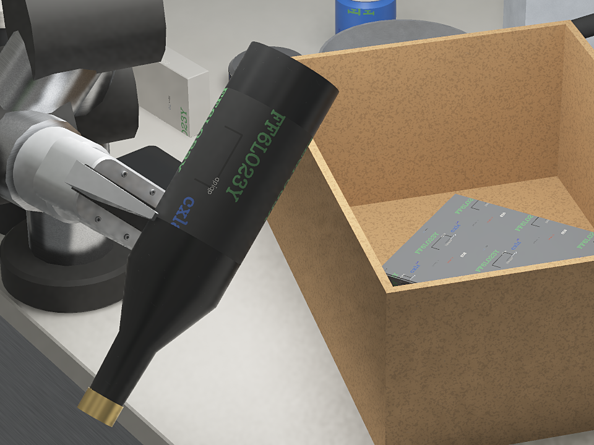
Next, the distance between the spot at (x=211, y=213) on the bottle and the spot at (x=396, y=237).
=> Just about 1.7 ft.
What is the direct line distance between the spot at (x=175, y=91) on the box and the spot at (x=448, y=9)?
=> That's roughly 1.3 ft.
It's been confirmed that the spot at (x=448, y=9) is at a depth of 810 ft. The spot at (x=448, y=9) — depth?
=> I think there's been a mix-up: it looks like 8.6 ft, not 810 ft.
